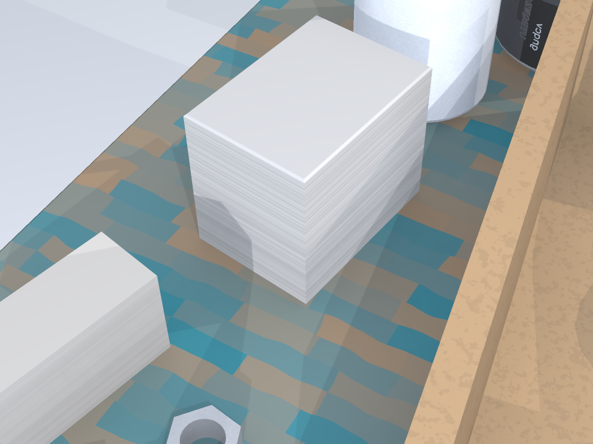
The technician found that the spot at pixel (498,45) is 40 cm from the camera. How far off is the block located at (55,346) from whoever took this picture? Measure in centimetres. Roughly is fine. 26
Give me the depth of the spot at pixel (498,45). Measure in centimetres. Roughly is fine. 40
